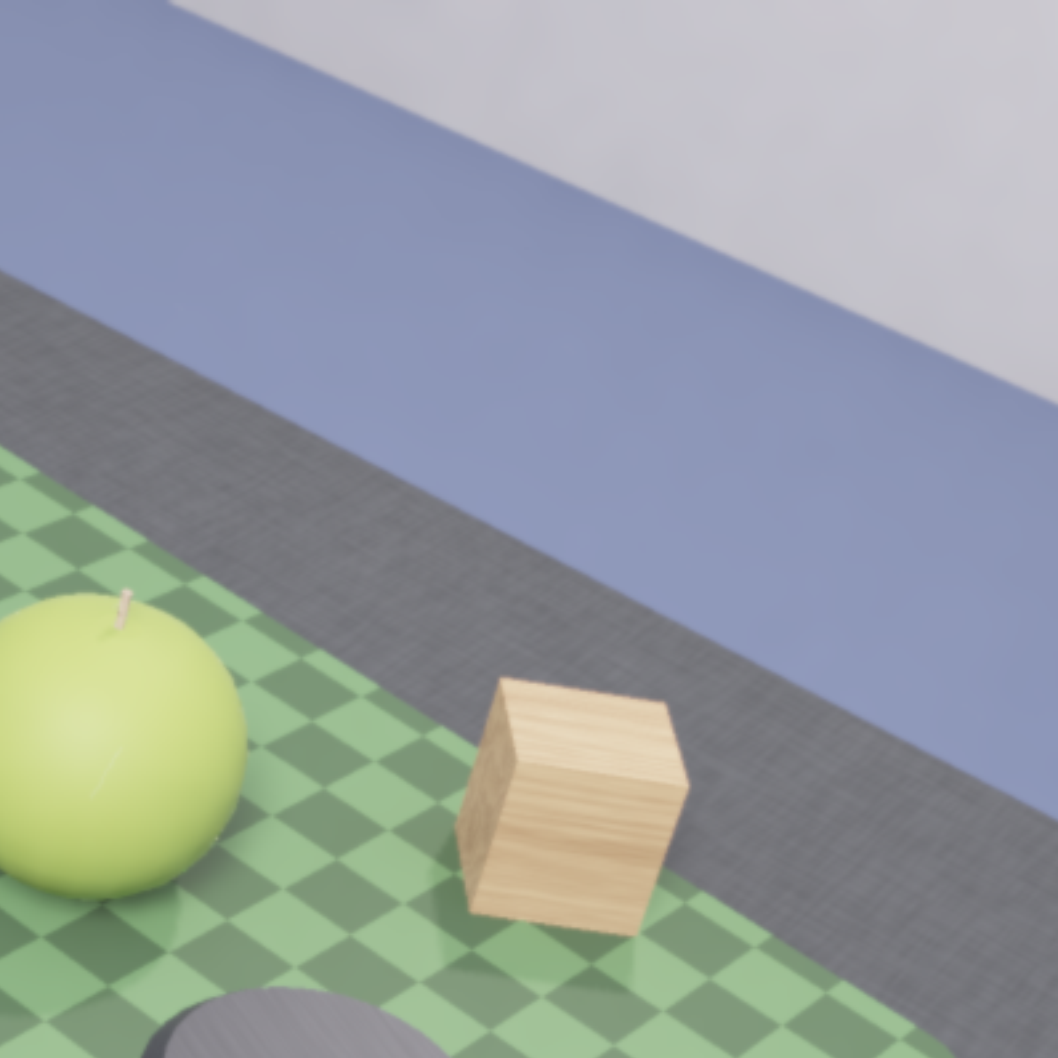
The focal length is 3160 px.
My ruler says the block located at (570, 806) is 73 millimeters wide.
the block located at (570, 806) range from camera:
1039 millimeters
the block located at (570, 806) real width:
73 millimeters
